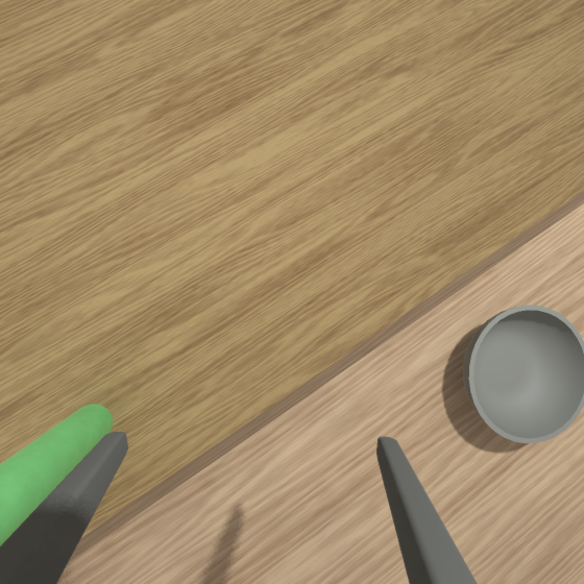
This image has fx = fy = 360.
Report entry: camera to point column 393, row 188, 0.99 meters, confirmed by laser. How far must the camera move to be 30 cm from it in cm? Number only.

69

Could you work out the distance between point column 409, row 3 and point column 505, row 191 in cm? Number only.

59

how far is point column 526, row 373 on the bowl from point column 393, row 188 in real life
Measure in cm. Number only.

83.1

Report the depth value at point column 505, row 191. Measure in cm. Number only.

104.4

